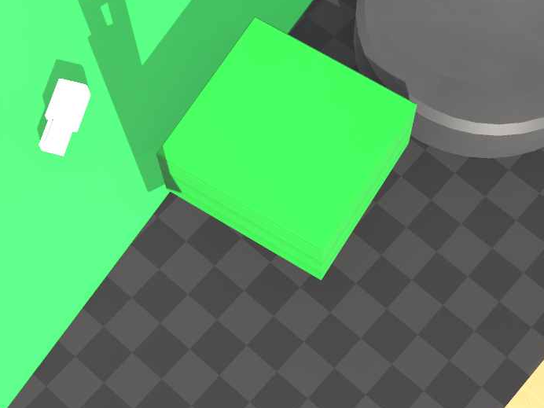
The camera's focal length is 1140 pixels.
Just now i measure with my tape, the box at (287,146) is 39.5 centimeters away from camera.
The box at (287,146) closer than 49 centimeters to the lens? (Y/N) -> Y
